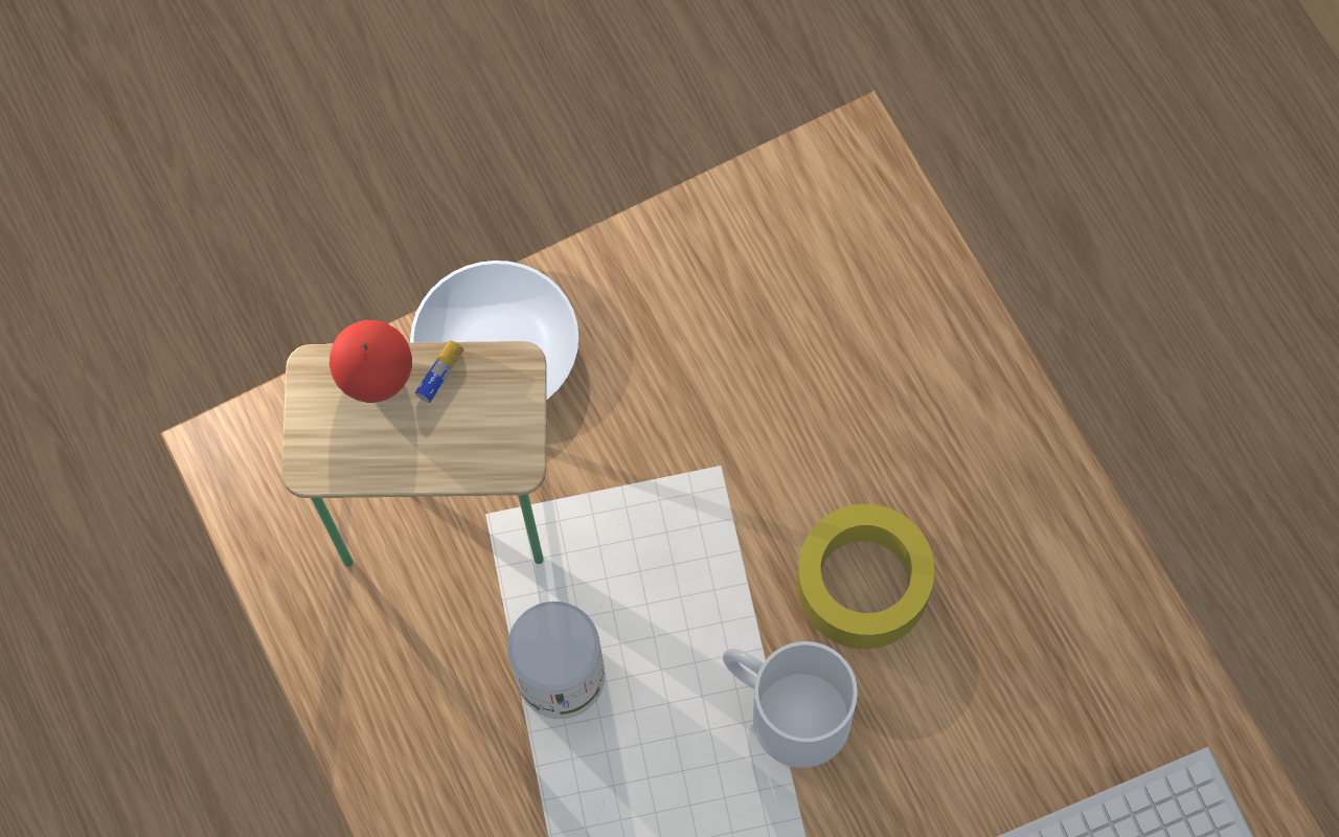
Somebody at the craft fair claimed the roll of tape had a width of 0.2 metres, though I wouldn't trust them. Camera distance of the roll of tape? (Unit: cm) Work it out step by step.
Physical size ~ 11.3 cm
Edge pixels: (797, 576), (933, 576)
Apparent size = 933 - 797 = 136 px
Focal length ~ 2560 px
Distance = focal length * physical size / apparent size = 2560 * 11.3 / 136 = 212.7 cm
